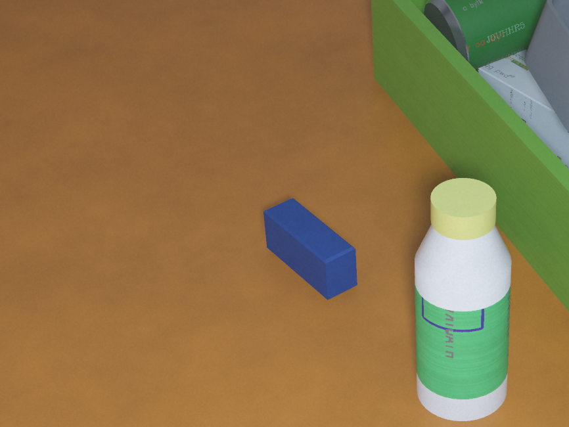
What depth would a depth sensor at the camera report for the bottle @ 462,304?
About 69.2 cm.
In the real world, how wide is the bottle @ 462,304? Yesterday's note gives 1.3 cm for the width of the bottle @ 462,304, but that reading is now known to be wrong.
About 4.5 cm.
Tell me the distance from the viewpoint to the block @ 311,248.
About 80.1 cm.
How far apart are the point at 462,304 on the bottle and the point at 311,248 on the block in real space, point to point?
About 13.8 cm.
